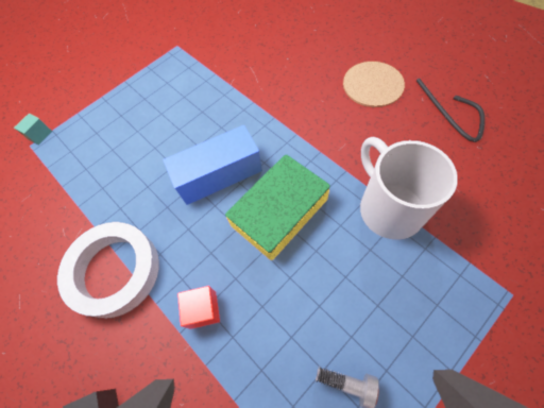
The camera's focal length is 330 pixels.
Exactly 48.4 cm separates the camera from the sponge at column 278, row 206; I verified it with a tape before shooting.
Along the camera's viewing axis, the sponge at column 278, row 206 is 48.4 cm out.
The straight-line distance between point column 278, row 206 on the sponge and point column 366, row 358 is 23.6 cm.
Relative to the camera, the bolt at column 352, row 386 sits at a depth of 39.3 cm.
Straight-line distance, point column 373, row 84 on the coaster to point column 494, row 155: 24.7 cm.
